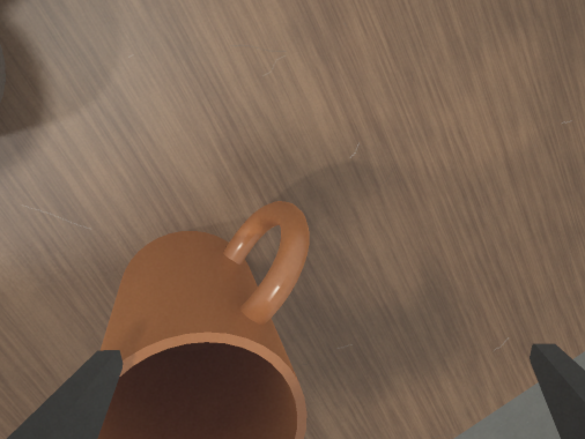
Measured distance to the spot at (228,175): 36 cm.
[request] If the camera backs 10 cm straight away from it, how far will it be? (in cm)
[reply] 46 cm.
